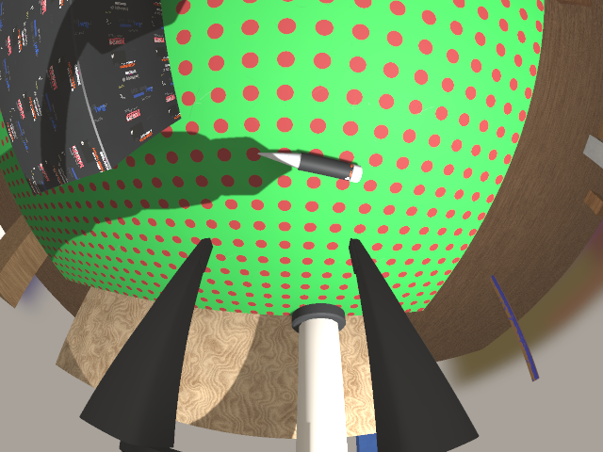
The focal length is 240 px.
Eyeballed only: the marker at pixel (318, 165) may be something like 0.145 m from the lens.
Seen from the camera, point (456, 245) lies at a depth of 0.269 m.
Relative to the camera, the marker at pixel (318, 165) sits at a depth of 0.188 m.
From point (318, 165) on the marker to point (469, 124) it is 0.153 m.
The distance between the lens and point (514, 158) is 1.027 m.
